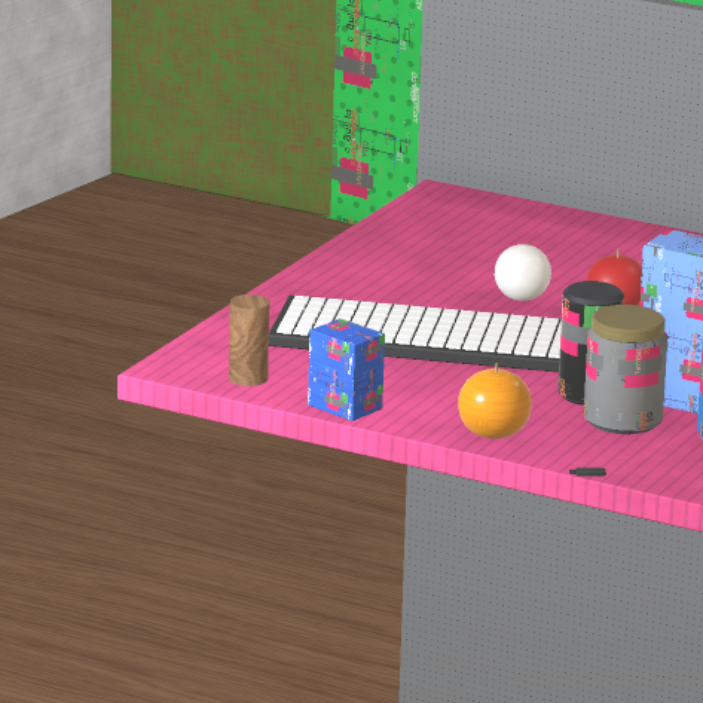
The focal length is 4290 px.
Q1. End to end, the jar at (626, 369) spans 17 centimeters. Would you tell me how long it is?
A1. 17 centimeters

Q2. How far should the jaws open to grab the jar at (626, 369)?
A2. about 10 centimeters

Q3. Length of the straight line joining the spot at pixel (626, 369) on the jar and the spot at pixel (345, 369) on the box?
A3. about 37 centimeters

